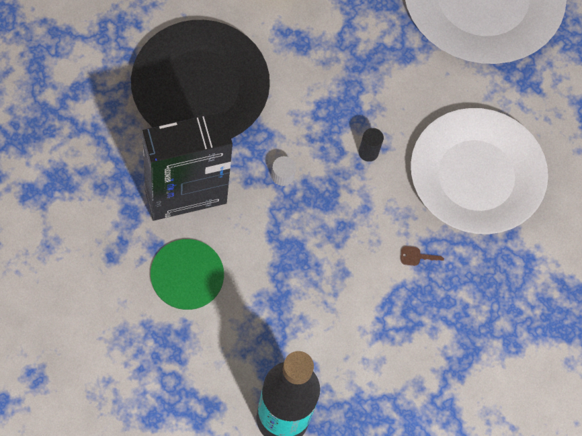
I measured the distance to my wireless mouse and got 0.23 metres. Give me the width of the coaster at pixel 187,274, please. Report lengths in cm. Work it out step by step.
Depth ≈ 175.6 cm
Edge pixels: (150, 274), (223, 274)
Size in the image = 223 - 150 = 73 px
Focal length ≈ 1480 px
Real size = depth · size in the image / focal length = 175.6 · 73 / 1480 = 8.7 cm
